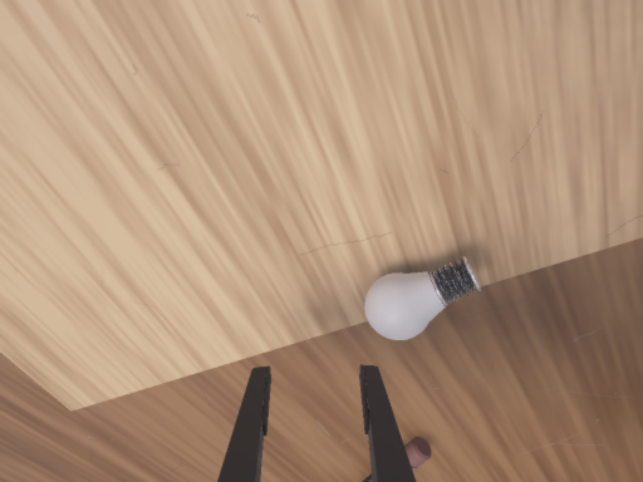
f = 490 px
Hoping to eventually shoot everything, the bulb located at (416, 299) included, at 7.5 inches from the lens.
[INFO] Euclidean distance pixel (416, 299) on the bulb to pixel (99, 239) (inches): 3.8
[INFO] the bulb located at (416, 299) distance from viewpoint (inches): 5.8
